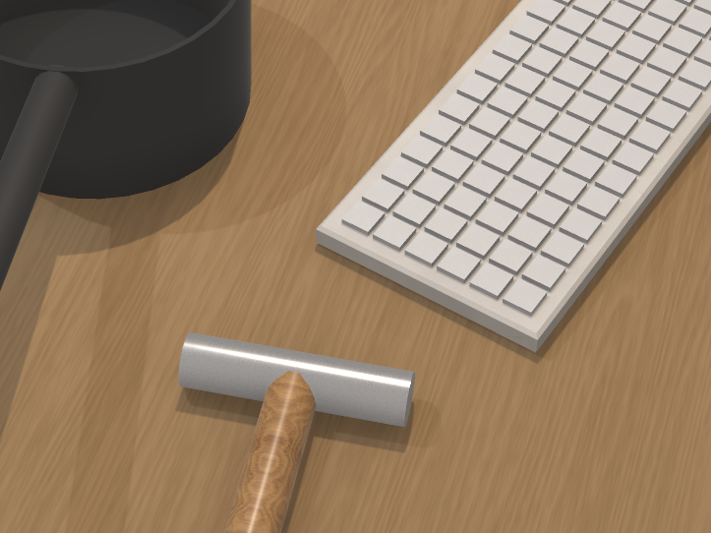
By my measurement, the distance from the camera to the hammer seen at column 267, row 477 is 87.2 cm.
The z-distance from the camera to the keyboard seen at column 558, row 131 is 102.9 cm.
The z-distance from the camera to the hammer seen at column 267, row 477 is 87.2 cm.
